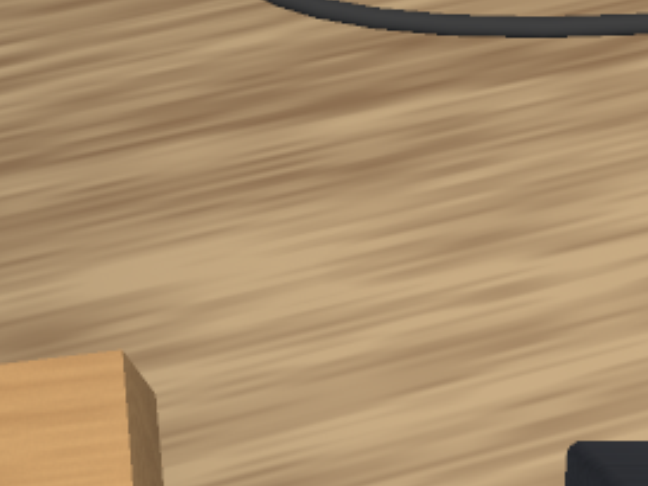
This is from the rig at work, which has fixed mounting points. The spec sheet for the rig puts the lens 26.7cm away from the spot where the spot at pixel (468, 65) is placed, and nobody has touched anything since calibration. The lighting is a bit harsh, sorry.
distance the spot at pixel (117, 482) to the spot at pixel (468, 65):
18cm
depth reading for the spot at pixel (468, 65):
26.7cm
